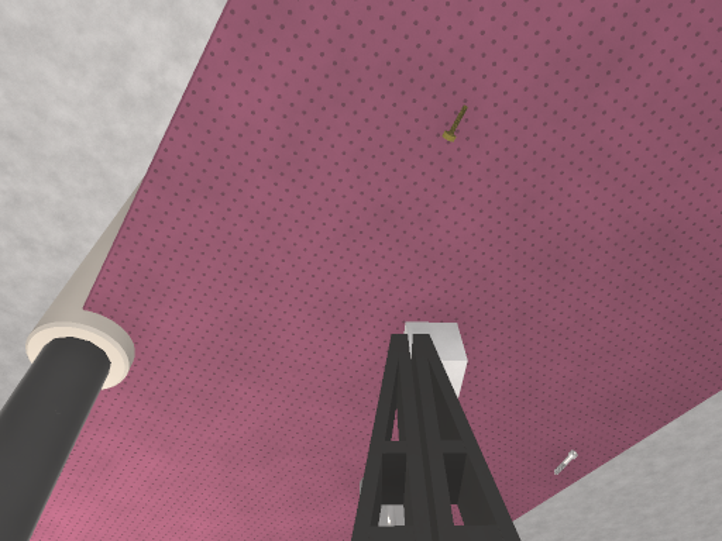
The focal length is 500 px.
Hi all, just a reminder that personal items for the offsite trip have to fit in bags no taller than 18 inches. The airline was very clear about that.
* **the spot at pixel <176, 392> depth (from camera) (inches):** 20.5
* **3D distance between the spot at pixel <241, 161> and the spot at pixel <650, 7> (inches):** 11.6
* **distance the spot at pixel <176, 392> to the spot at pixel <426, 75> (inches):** 15.5
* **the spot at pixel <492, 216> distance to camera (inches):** 16.1
